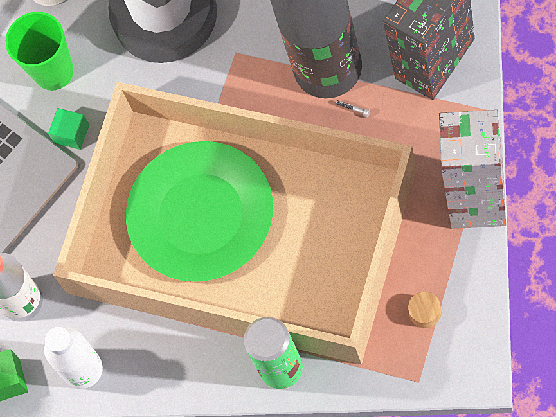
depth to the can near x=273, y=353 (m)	2.4
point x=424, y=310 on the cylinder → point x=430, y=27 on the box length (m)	0.34
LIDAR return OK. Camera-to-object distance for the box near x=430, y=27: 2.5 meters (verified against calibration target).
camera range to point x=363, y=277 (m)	2.59
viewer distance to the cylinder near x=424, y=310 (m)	2.54
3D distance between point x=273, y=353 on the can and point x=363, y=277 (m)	0.21
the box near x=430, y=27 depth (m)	2.5
